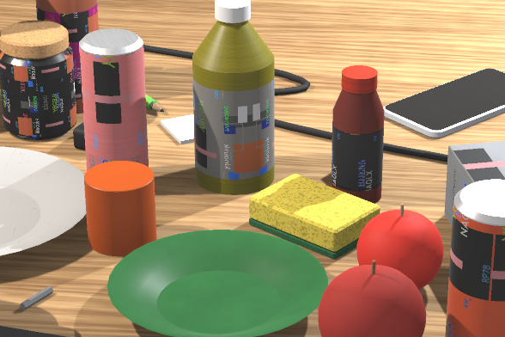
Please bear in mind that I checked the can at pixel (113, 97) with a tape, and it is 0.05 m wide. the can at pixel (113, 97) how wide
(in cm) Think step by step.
Actual size = 5.0 cm (given)
There's nothing to calculate: the width is 5.0 cm.
